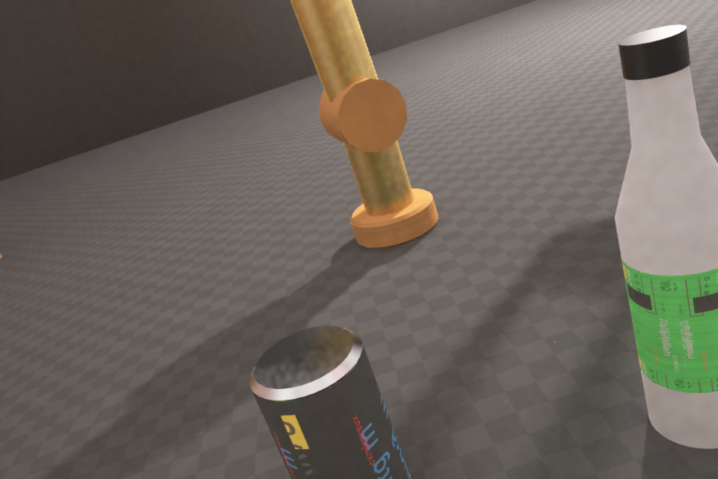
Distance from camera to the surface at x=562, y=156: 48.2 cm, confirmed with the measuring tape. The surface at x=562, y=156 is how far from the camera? 48.2 cm
